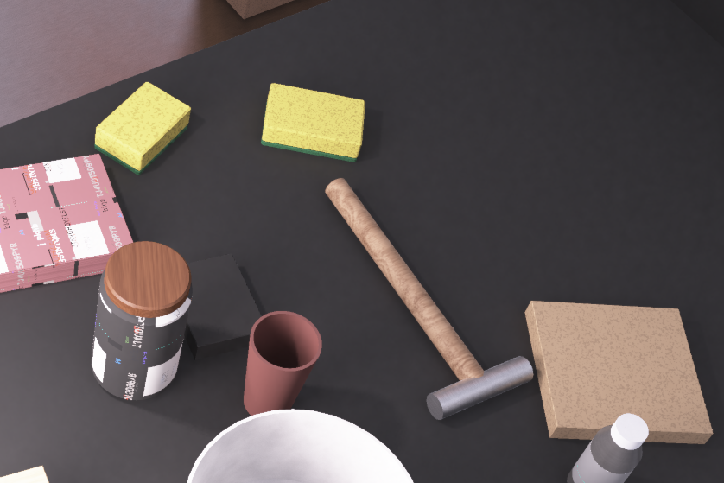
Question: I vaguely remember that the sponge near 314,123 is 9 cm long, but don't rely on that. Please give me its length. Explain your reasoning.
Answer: Depth ≈ 150.8 cm
Edge pixels: (265, 113), (362, 131)
Span in the image = √((362 − 265)² + (131 − 113)²) = 99 px
Focal length ≈ 1390 px
Actual span = depth × span in the image ÷ focal length = 150.8 × 99 ÷ 1390 = 10.7 cm
